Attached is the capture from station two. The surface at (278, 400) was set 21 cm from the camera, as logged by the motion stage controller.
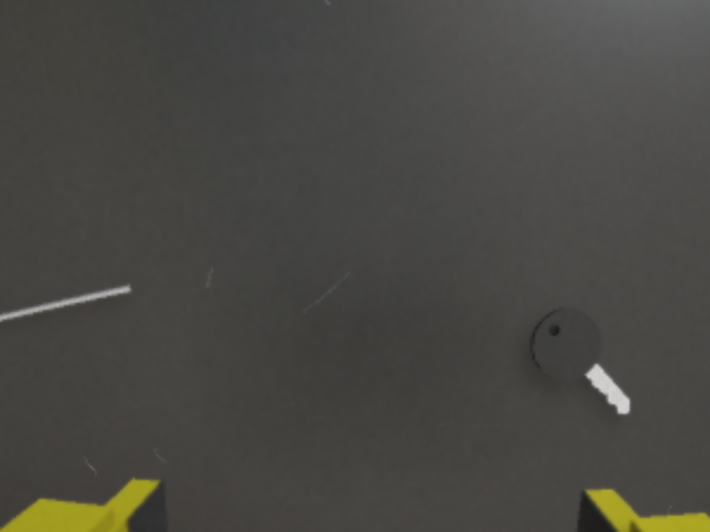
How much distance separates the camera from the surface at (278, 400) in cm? 21 cm
